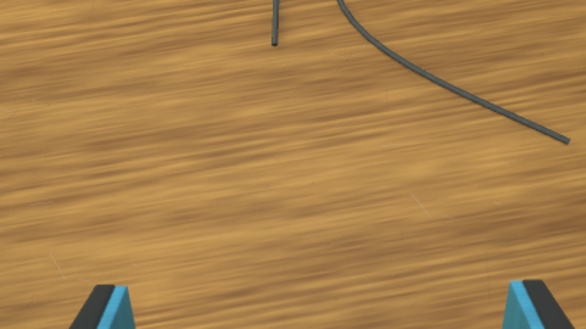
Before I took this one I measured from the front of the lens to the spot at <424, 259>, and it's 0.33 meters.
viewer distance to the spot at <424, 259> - 0.33 meters
